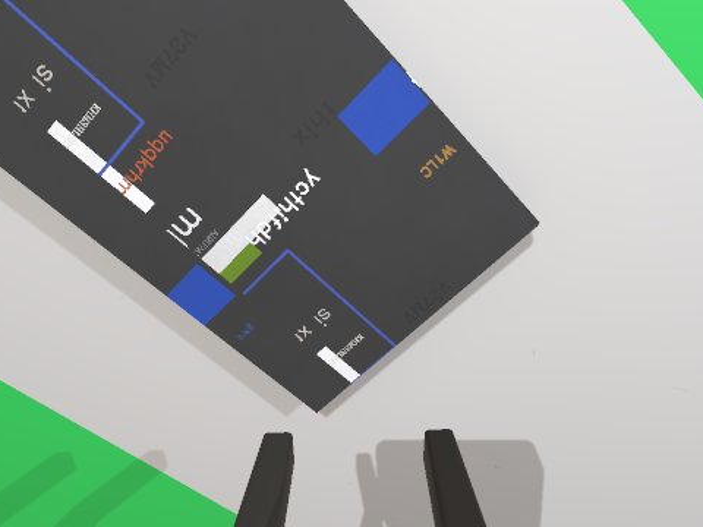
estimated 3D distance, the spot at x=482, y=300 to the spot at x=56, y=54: 18.4 cm
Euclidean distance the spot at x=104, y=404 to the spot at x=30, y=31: 16 cm
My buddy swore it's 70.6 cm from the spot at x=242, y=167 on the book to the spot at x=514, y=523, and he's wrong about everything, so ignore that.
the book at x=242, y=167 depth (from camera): 17.4 cm
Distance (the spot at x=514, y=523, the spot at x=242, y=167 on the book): 23.6 cm
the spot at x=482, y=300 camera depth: 21 cm
